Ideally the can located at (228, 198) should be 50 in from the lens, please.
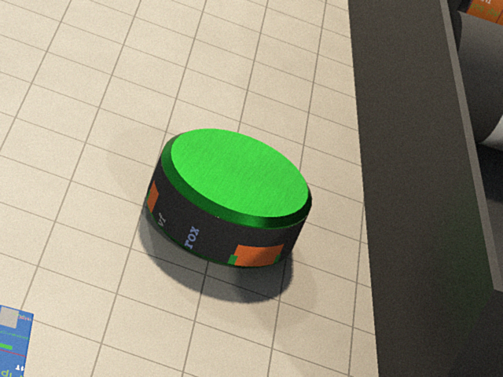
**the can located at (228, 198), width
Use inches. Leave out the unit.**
3.3

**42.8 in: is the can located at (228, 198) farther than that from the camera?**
No.

